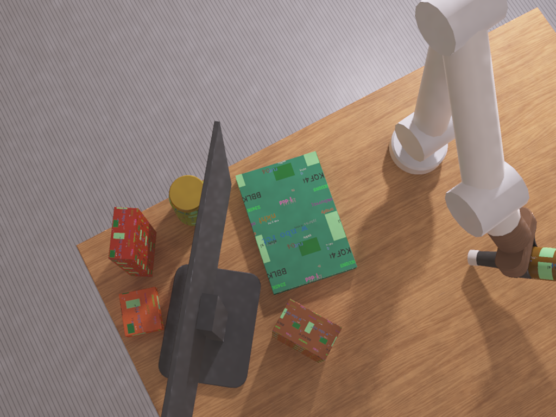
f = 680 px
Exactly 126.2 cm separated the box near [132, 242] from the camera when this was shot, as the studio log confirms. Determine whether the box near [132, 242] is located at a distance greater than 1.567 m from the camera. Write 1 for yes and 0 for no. 0
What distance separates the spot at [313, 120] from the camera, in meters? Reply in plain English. 2.412 m from the camera.
